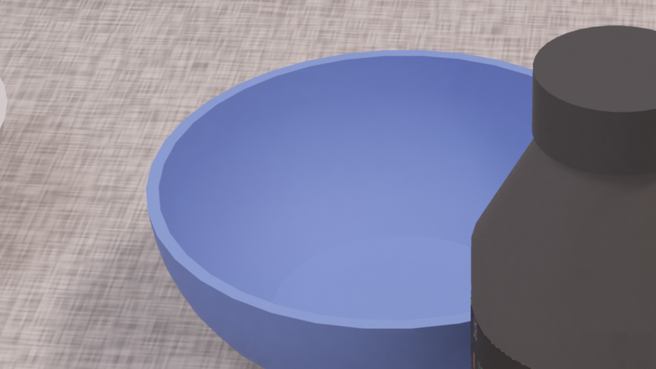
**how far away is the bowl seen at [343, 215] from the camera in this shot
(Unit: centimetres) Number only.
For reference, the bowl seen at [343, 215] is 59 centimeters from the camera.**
59

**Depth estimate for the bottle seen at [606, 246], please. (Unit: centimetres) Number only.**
39.8

